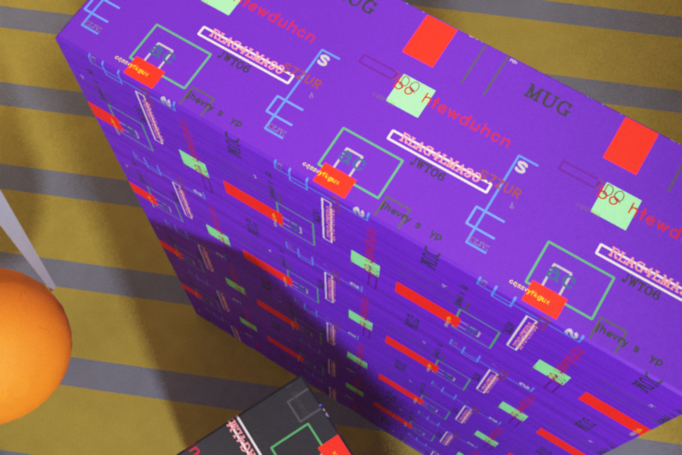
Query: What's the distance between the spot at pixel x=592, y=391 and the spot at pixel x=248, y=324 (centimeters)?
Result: 23
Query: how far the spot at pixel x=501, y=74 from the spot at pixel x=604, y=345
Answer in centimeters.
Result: 7.8
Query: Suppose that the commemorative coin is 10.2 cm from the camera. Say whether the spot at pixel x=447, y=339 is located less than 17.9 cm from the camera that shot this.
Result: No
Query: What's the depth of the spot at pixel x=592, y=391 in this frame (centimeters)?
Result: 25.1
